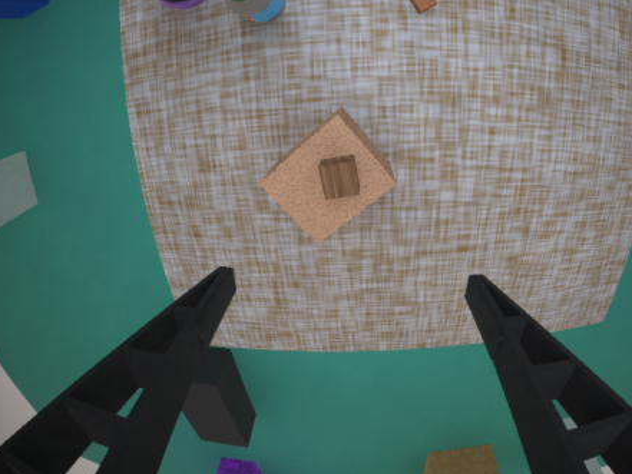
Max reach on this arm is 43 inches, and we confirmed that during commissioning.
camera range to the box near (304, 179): 14 inches.
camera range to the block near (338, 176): 13 inches.
